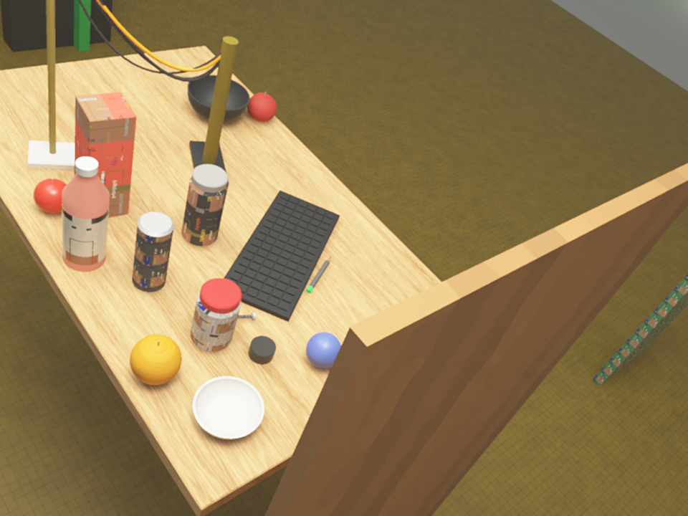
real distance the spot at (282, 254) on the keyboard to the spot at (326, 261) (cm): 8.5
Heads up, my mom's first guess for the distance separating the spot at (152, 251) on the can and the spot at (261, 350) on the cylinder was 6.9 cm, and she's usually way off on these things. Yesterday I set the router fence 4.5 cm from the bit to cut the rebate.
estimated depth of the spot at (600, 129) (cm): 399.3
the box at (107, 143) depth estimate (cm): 106.5
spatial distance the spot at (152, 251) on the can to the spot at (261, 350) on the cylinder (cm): 22.2
